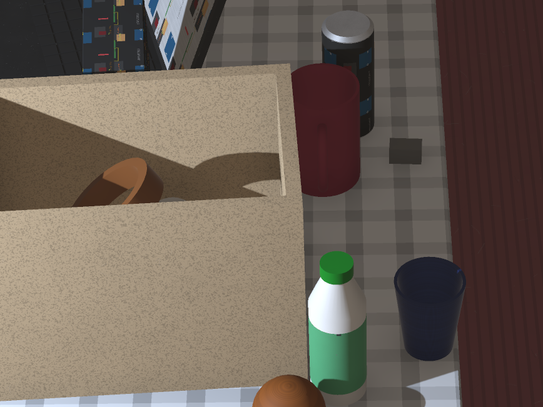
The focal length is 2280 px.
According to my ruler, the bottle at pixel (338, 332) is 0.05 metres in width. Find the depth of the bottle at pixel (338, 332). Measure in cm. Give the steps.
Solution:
True span ≈ 5.0 cm (as stated)
Edge pixels: (309, 328), (366, 328)
Span in pixels = 366 − 309 = 57 px
Depth = focal length × true span / span in pixels = 2280 × 5.0 / 57 = 200.0 cm
